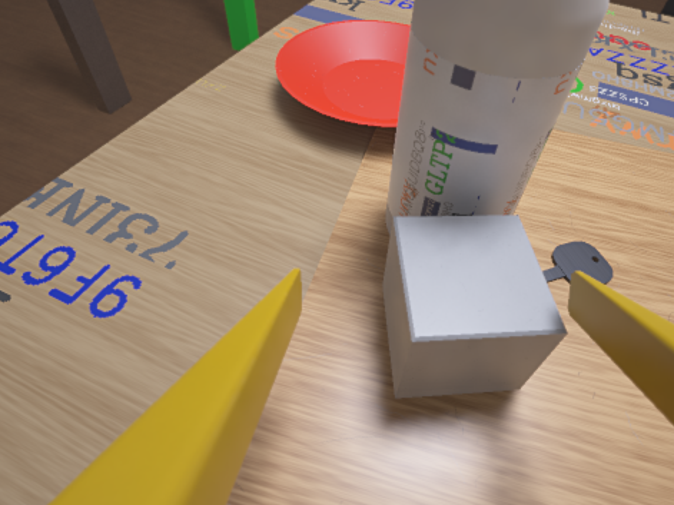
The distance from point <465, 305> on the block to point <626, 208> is 0.17 m.
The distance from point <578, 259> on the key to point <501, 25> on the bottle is 0.15 m.
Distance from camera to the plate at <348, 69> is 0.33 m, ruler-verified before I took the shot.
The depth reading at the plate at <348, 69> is 0.33 m.
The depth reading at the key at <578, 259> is 0.22 m.
